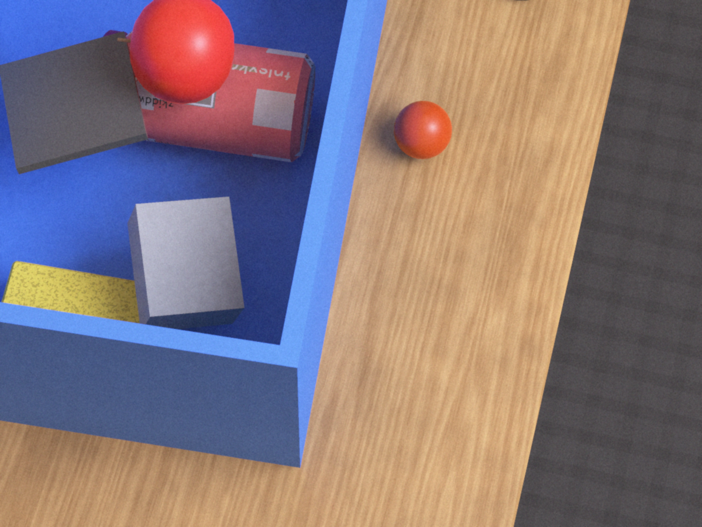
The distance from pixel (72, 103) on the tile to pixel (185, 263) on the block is 0.15 m.
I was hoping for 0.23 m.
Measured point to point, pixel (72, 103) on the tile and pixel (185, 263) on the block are 0.15 m apart.
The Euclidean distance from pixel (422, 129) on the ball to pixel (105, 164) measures 0.24 m.
